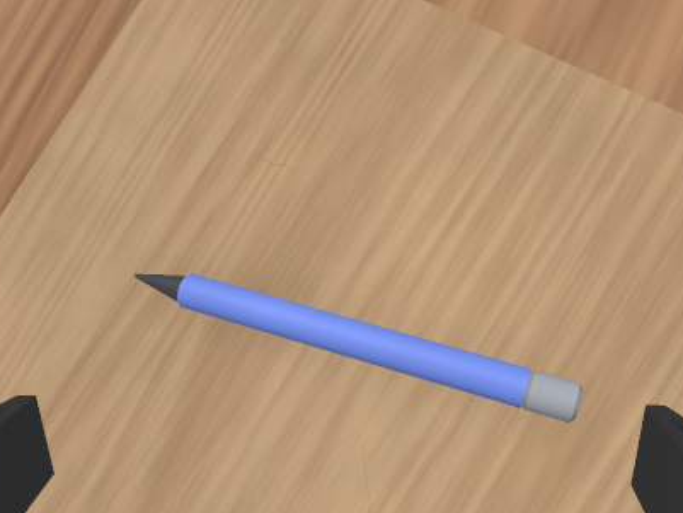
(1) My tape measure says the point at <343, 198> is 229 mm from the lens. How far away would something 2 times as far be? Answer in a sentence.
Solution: Going by the figure you gave, it's 458 mm.
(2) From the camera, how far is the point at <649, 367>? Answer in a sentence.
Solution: The depth is 187 mm.
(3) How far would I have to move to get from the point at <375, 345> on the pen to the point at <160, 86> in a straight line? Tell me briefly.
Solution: 144 mm
